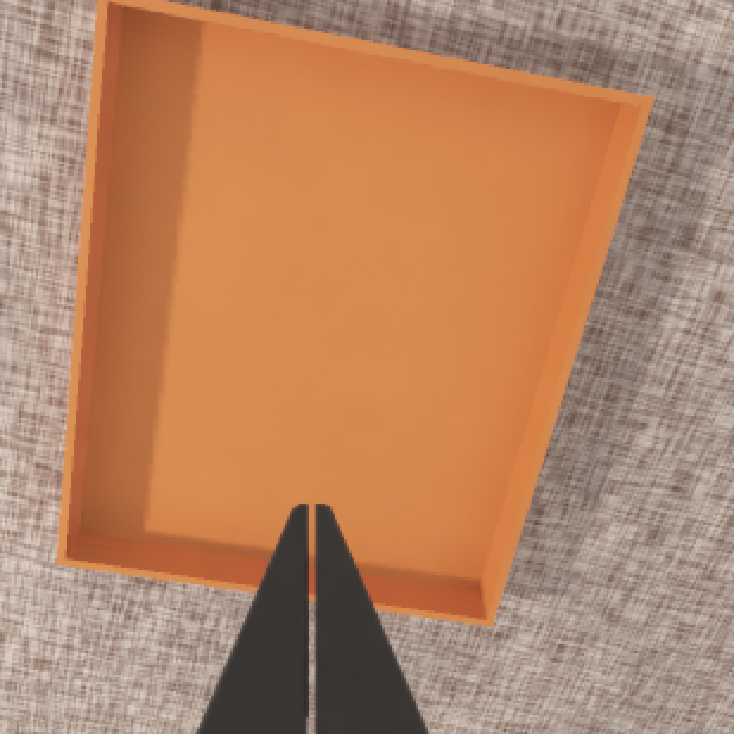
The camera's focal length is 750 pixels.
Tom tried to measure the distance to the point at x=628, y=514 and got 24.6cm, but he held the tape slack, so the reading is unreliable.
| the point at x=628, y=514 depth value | 33cm |
